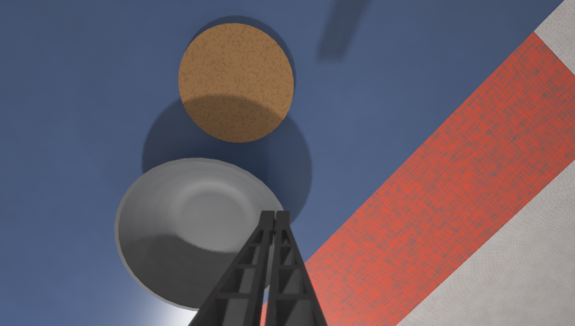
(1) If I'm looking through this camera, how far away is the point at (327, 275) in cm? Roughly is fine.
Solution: 27
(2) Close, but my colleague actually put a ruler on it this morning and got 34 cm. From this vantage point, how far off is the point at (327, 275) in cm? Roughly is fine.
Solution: 34
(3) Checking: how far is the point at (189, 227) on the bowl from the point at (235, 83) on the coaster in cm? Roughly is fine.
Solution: 17
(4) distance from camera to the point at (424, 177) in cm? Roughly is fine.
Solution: 31
